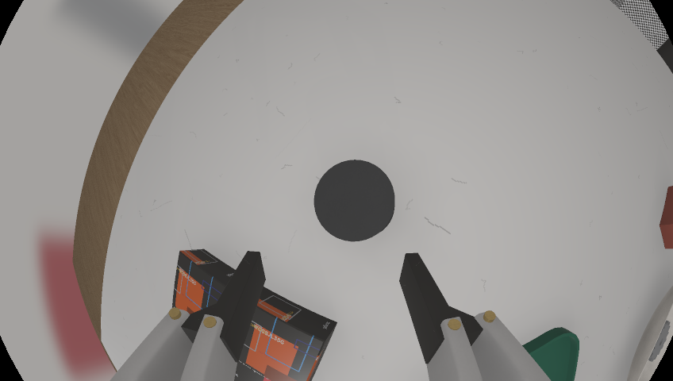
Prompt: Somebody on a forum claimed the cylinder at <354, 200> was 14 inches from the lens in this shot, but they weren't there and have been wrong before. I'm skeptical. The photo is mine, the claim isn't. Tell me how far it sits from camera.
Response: 4.2 inches

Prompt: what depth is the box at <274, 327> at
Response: 4.4 inches

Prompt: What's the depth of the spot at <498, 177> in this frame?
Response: 4.7 inches

